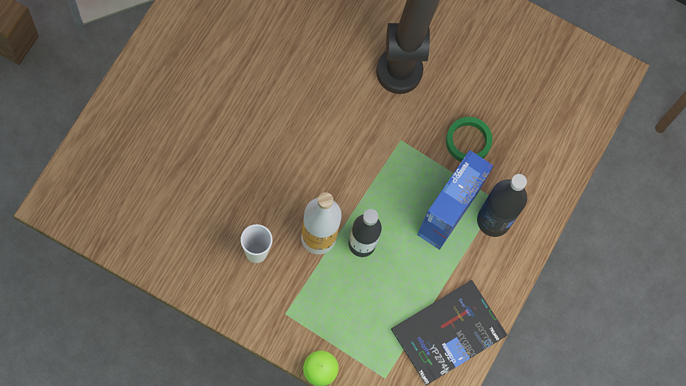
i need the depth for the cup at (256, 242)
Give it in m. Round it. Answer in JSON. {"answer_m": 3}
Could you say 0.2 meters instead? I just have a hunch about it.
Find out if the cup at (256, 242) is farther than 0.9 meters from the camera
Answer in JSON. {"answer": true}
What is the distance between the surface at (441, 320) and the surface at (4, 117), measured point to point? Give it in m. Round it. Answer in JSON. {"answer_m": 1.5}
